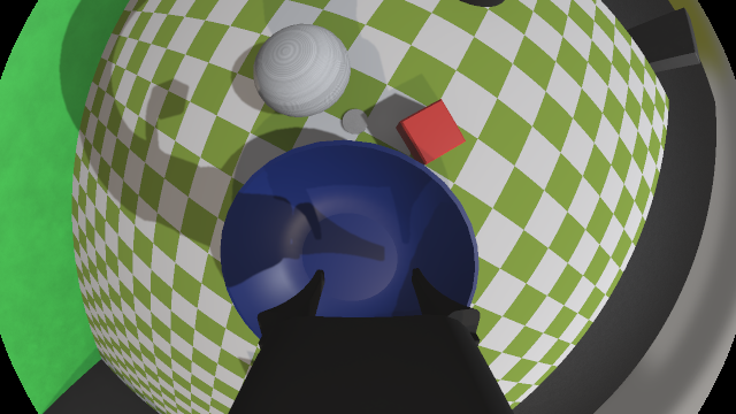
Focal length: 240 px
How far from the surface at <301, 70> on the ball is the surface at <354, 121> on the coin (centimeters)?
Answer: 6.9 cm.
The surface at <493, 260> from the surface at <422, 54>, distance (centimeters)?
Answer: 19.1 cm.
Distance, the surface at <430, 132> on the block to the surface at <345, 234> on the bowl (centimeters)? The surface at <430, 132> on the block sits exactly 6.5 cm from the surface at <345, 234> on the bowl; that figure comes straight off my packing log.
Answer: 6.5 cm.
